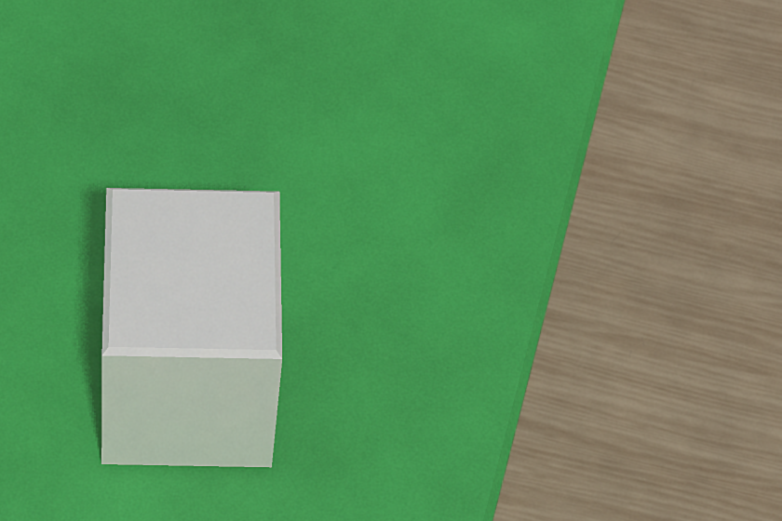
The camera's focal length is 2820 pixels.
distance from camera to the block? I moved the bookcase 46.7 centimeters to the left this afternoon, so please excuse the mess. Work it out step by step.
Physical span ≈ 4.0 cm
Edges: (102, 325), (281, 329)
Span in the image = √((281 - 102)² + (329 - 325)²) = 179 px
Depth = focal length × physical span / span in the image = 2820 × 4.0 / 179 = 63.0 cm
